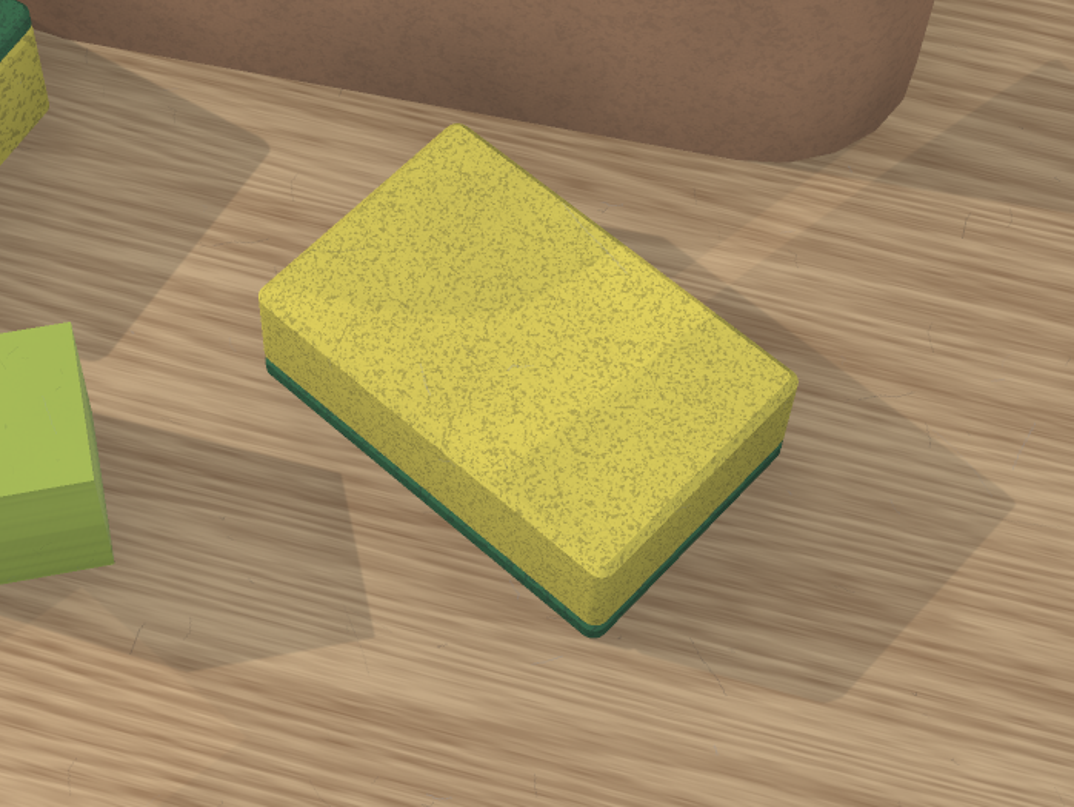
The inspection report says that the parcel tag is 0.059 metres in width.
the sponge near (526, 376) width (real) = 0.074 metres
